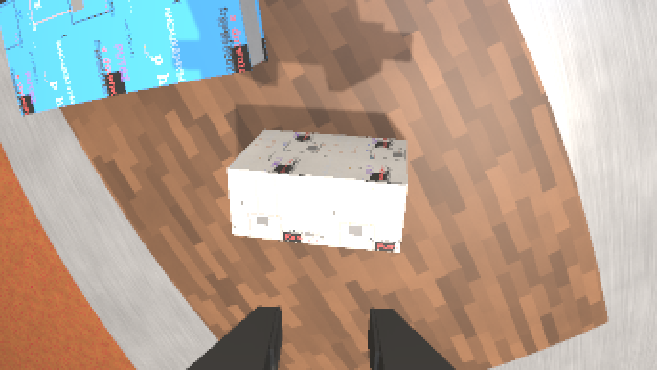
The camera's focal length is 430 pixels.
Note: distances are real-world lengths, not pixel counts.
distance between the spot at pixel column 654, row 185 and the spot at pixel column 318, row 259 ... 266 mm
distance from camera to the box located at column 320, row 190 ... 226 mm
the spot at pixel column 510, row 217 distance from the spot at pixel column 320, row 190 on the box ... 150 mm
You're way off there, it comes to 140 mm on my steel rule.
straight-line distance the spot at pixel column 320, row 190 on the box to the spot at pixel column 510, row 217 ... 140 mm
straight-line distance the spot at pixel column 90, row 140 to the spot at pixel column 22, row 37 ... 97 mm
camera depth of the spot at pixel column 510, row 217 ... 271 mm
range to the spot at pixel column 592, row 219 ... 262 mm
